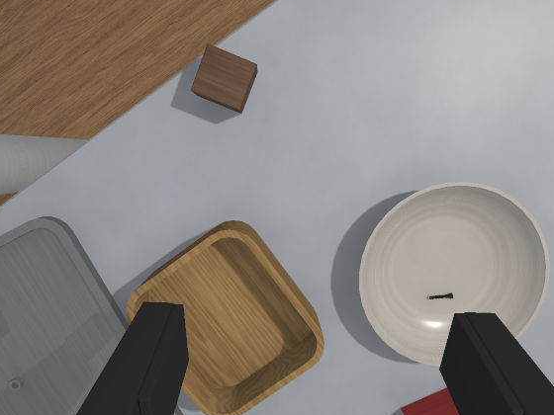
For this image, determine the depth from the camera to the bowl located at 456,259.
approximately 13.7 inches
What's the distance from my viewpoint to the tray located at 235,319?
approximately 13.8 inches
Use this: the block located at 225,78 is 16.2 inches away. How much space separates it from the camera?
16.2 inches
